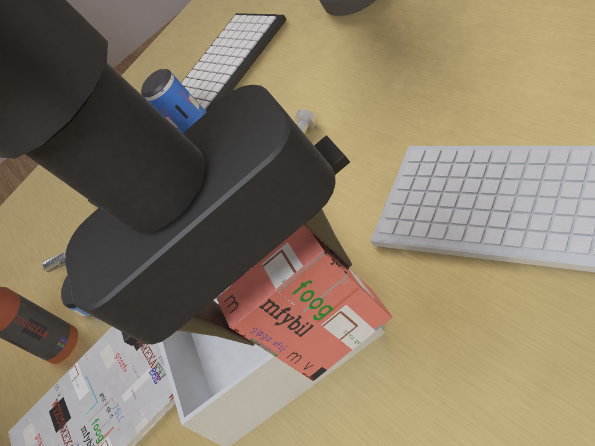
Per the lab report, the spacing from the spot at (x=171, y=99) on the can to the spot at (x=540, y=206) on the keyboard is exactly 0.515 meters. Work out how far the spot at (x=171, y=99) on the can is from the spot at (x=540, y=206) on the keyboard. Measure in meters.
0.515
